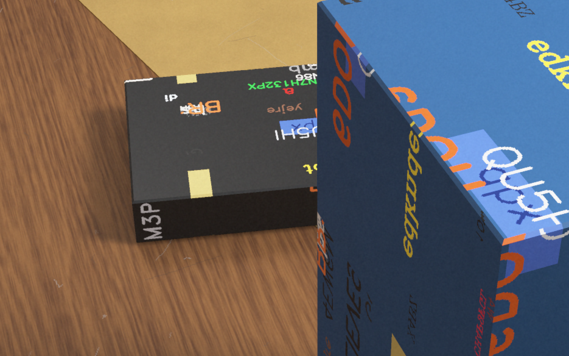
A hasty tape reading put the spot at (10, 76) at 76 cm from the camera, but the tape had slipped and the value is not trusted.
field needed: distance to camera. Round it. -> 60 cm.
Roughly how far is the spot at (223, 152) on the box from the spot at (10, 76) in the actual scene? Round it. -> Approximately 14 cm.
